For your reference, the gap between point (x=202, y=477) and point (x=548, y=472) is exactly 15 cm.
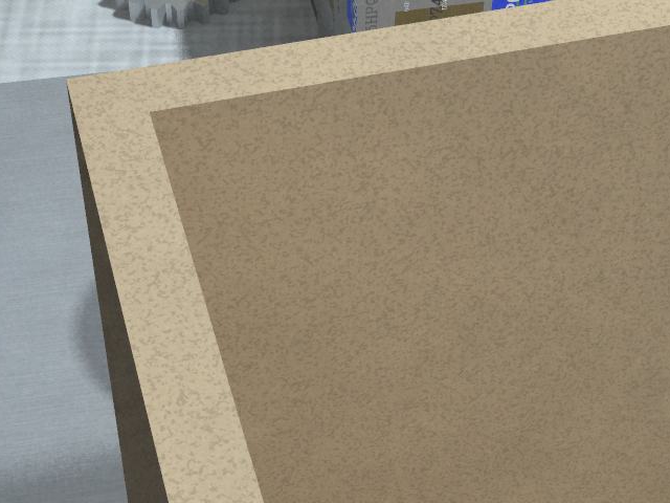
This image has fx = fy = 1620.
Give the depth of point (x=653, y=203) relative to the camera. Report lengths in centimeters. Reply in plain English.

The camera is 27.6 cm from point (x=653, y=203).

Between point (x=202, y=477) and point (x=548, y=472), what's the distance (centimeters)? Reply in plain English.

15 cm, going by the figure you gave.

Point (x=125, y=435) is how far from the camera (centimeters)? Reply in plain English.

26.7 cm from the camera.

